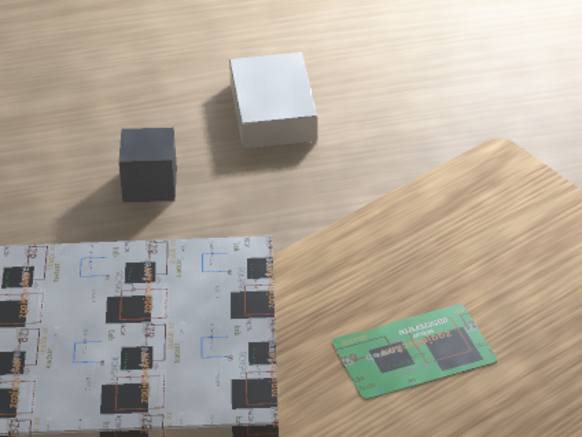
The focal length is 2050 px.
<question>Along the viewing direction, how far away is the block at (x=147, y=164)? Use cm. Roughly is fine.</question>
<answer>131</answer>
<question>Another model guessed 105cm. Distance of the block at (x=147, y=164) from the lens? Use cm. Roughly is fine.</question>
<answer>131</answer>
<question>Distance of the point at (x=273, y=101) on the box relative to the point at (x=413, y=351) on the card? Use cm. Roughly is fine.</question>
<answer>24</answer>
